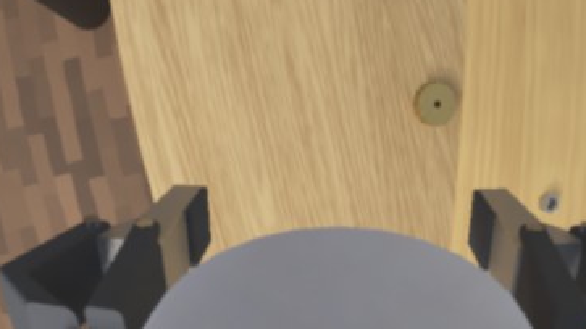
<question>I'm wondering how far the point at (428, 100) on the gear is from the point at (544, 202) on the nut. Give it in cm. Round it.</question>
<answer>14 cm.</answer>
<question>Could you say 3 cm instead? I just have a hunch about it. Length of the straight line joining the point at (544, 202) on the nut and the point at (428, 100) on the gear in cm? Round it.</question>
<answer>14 cm.</answer>
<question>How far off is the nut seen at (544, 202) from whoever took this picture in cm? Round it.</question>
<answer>40 cm.</answer>
